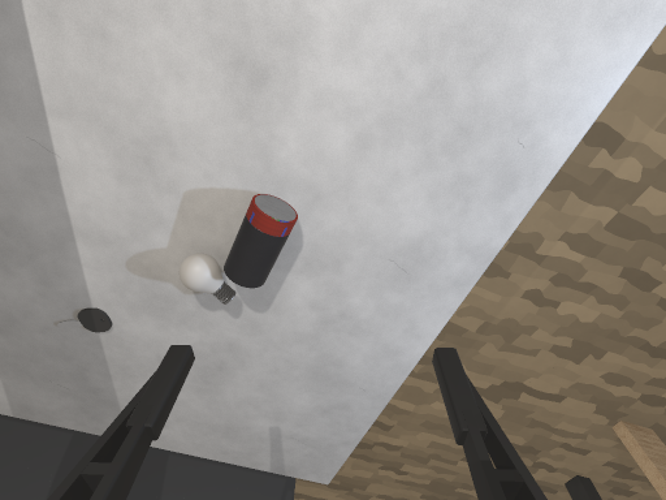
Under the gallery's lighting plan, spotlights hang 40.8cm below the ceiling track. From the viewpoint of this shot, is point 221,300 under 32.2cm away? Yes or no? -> Yes
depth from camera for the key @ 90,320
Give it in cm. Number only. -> 30.8
